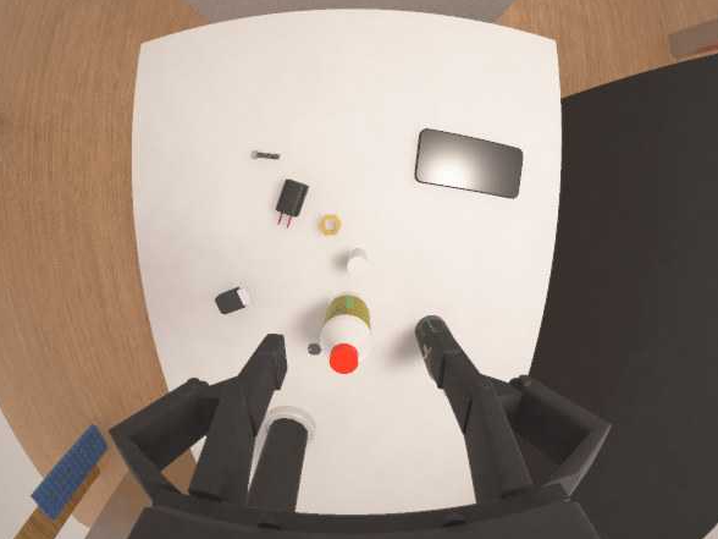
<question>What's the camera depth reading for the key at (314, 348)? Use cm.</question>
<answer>45.8 centimetres</answer>
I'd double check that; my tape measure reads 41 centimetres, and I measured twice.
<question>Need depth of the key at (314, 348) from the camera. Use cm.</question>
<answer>41 centimetres</answer>
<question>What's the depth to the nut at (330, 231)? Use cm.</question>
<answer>36.2 centimetres</answer>
